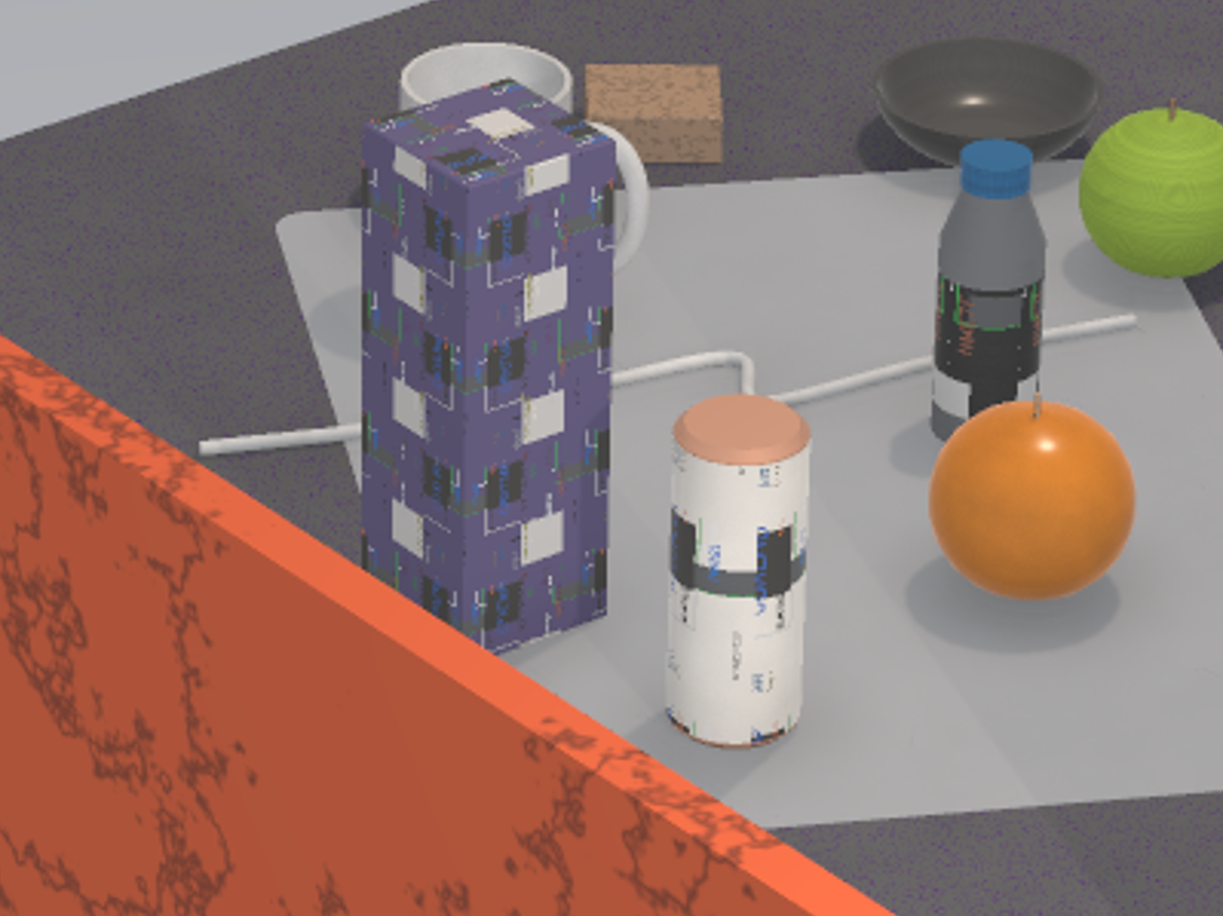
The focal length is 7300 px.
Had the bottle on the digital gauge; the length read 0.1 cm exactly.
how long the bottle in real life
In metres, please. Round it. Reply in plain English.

That 0.1 cm doesn't fit this picture. I'd estimate 0.1 meters.

